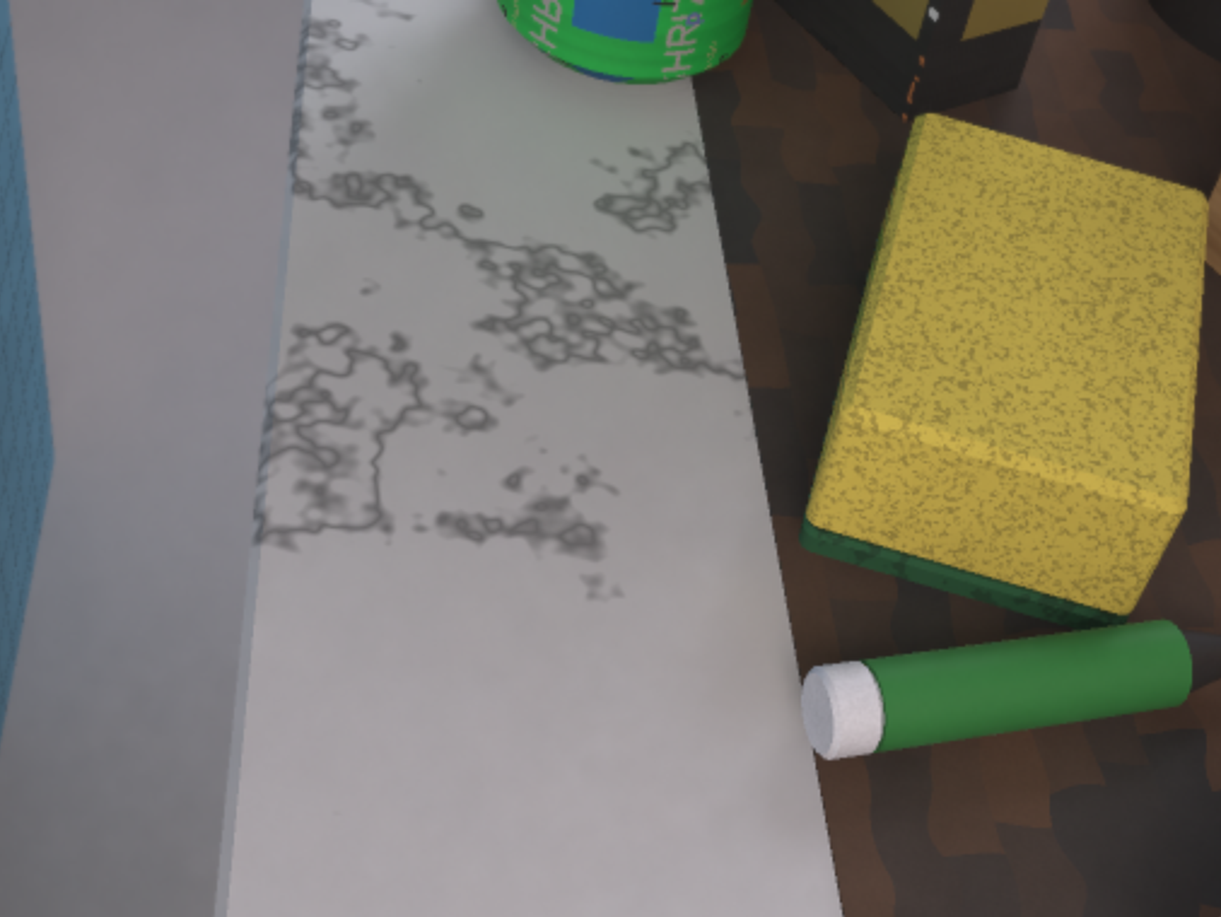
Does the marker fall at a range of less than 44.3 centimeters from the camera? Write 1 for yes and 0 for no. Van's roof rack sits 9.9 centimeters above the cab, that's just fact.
1.
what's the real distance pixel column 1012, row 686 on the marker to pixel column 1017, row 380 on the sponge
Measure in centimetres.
About 5.8 centimeters.
